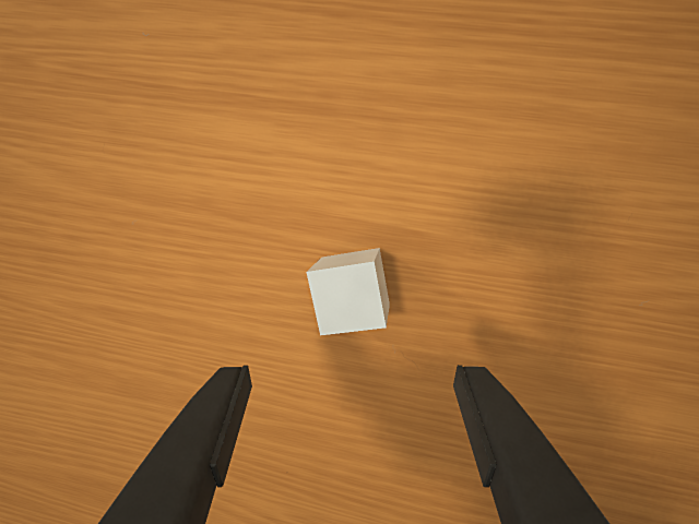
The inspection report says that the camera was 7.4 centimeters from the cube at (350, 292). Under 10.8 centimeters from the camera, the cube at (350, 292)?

Yes

